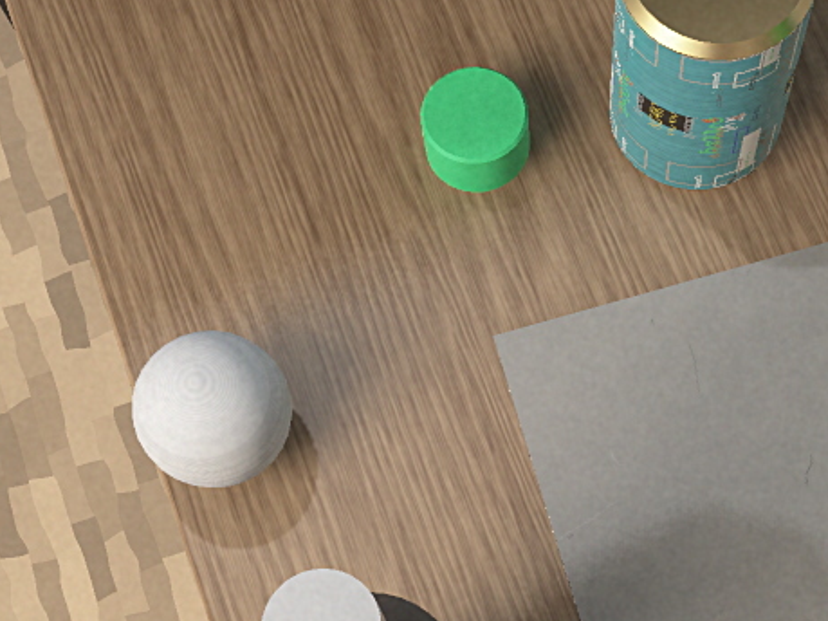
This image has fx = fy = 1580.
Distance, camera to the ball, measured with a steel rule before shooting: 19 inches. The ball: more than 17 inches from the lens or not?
yes
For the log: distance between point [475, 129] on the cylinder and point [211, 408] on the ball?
5.4 inches
